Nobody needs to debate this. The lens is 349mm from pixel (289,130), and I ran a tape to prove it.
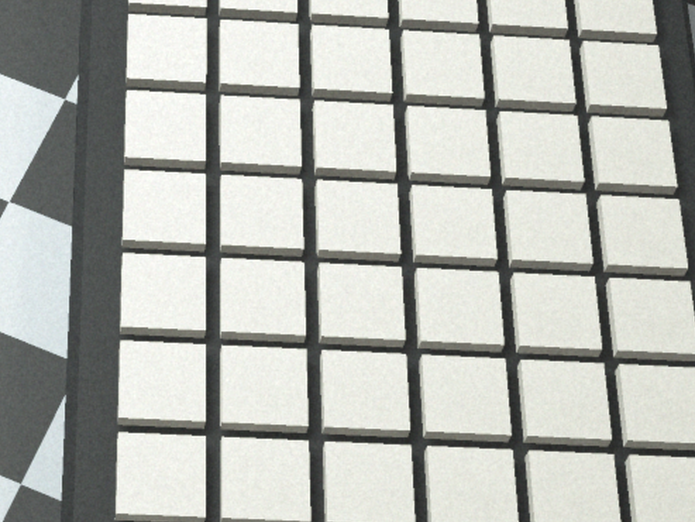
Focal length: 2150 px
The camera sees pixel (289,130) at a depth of 349mm.
